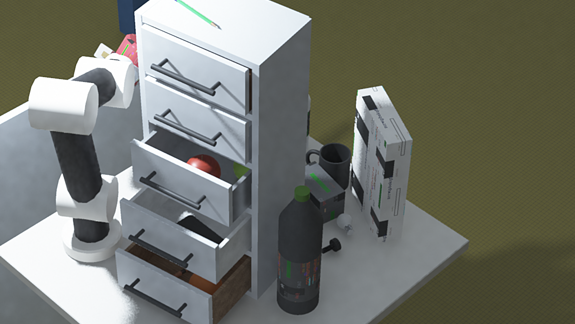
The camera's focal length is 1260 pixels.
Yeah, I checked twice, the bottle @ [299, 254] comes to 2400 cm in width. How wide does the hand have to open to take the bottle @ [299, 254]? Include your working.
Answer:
2400 cm can't be right, so I'll go by the picture.
Distance ~ 249.0 cm
Opposite edges: (278, 249), (321, 251)
Size in the image = sqrt((321 - 278)**2 + (251 - 249)**2) = 43 px
True size = distance * size in the image / focal length = 249.0 * 43 / 1260 = 8.5 cm
